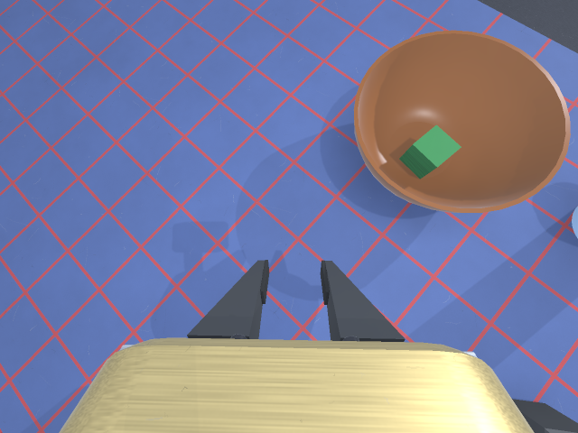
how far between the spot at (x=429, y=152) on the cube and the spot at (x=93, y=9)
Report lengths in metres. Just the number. 0.432
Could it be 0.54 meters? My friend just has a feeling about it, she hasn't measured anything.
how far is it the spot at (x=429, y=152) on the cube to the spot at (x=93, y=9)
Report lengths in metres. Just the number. 0.432
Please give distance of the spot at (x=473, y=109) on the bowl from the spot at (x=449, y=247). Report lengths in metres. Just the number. 0.126
